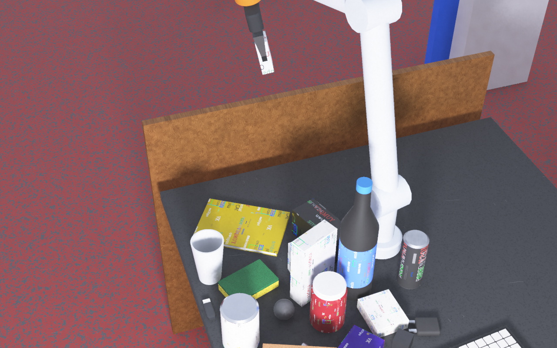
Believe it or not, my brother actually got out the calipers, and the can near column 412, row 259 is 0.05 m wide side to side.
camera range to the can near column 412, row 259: 1.51 m.
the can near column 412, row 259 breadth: 0.05 m.
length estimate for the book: 0.19 m.
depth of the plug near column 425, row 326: 1.49 m.
